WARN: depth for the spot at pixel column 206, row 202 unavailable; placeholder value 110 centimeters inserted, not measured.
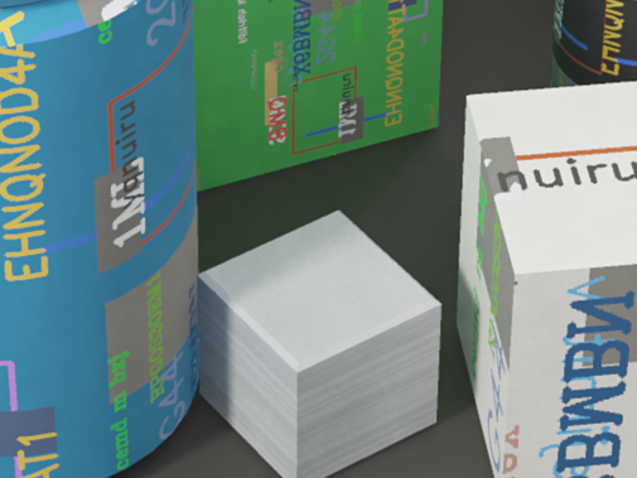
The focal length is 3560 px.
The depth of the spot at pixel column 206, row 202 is 84.4 centimeters.
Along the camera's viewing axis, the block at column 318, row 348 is 75 centimeters out.
